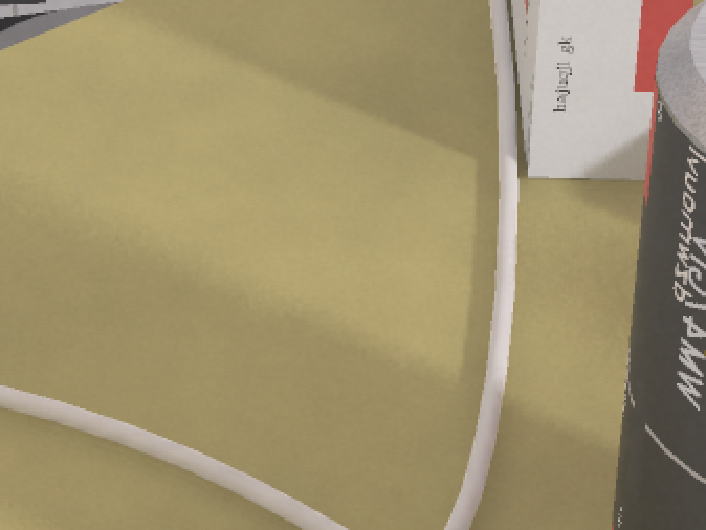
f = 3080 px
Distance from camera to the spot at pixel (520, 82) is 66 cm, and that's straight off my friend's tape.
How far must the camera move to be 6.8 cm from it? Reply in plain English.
It works out to 59.2 cm.
